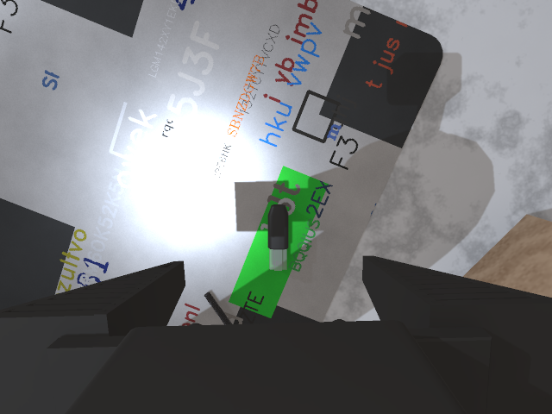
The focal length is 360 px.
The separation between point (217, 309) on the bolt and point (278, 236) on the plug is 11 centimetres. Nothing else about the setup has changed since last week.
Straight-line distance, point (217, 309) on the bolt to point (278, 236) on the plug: 11 centimetres.
